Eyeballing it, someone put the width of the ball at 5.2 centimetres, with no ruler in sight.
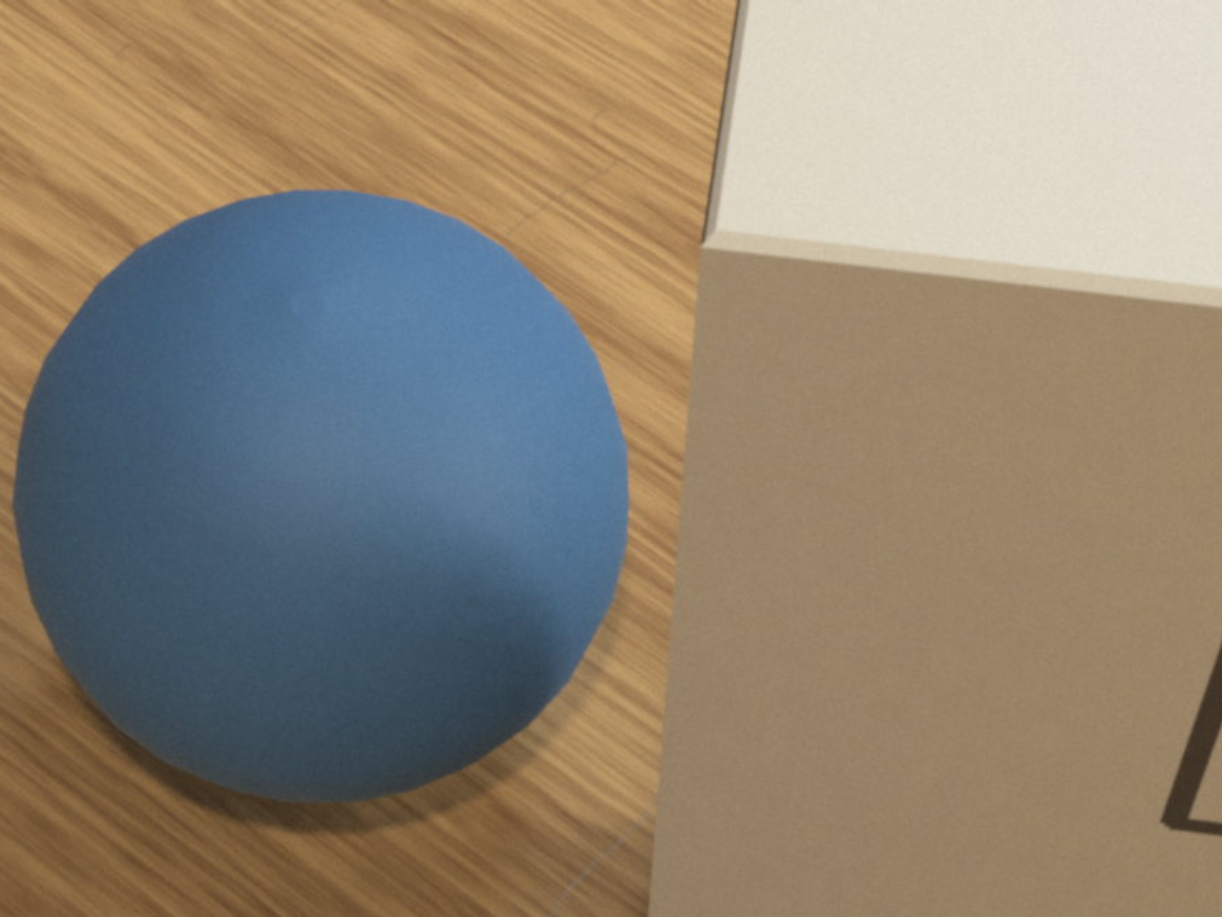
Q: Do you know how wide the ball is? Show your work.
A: Depth ≈ 33.6 cm
Edge pixels: (13, 497), (627, 497)
Size in pixels = 627 - 13 = 614 px
Focal length ≈ 3190 px
Real size = depth * size in pixels / focal length = 33.6 * 614 / 3190 = 6.5 cm
